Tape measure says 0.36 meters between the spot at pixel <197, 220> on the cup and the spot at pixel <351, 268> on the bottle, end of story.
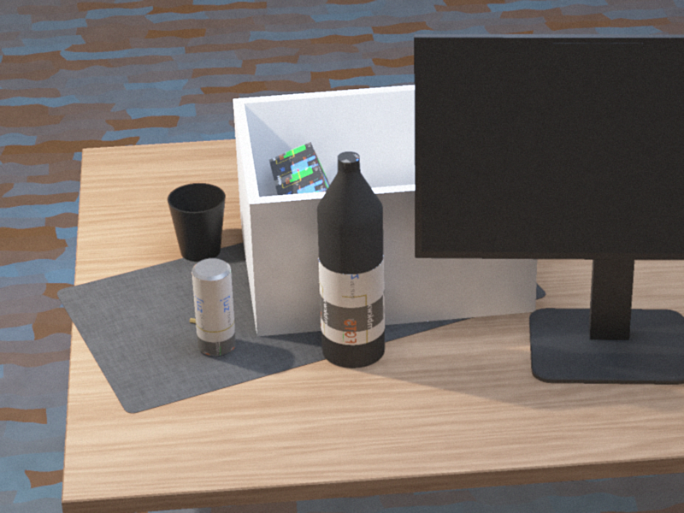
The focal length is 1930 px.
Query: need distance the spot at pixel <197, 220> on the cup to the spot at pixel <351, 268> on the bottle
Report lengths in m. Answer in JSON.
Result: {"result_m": 0.36}
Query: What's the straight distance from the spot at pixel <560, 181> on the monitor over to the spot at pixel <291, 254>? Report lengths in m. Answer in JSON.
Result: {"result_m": 0.39}
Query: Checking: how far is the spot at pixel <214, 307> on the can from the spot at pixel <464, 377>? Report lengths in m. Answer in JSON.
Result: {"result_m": 0.36}
